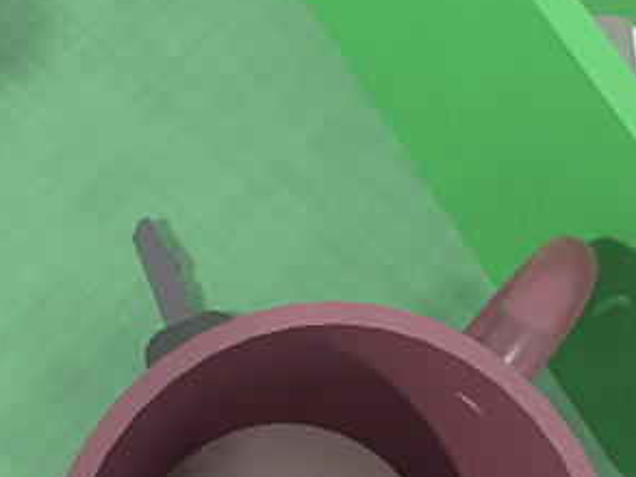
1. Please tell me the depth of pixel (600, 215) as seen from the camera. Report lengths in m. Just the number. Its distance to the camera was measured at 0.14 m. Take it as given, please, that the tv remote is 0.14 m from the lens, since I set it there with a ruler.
0.14
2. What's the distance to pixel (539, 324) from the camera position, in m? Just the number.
0.117
